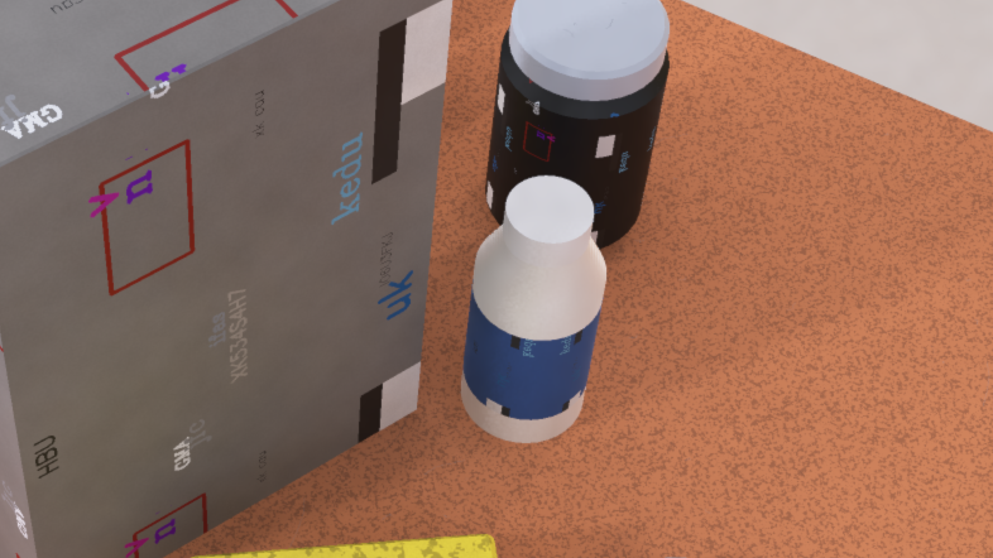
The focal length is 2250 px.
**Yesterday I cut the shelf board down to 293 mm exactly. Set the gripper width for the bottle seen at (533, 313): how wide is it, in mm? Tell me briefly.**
About 45 mm across.

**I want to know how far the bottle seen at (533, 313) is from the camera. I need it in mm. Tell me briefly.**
771 mm, roughly.

